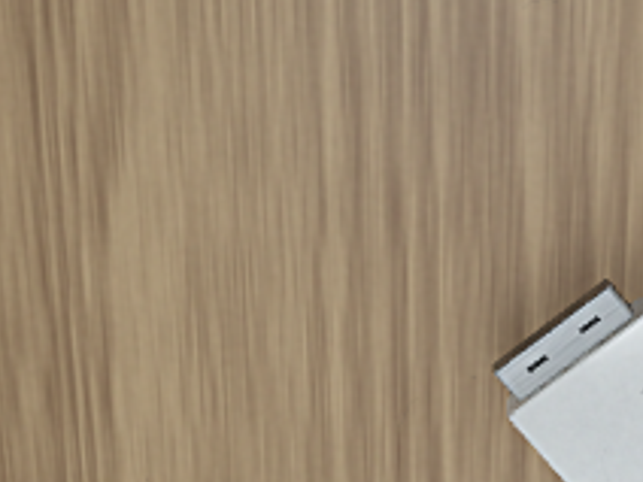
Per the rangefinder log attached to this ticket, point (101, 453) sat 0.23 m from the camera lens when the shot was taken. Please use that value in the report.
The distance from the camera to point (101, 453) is 0.23 m.
